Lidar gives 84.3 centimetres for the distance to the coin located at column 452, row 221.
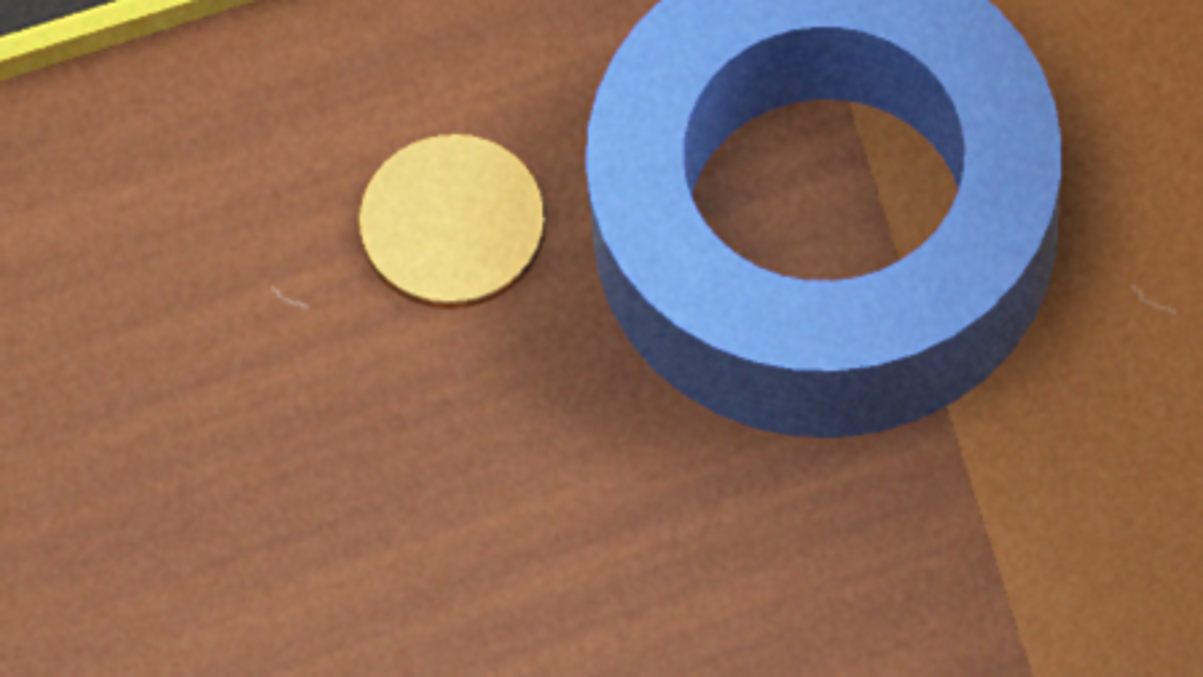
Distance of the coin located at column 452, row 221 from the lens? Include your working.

Depth = 84.3 cm (as stated)
Answer: 84.3 cm
